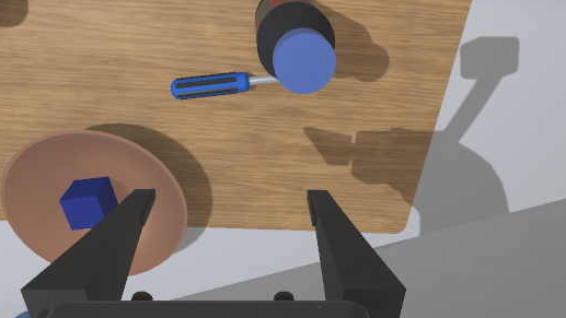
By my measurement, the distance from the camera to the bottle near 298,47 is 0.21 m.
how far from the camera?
0.21 m
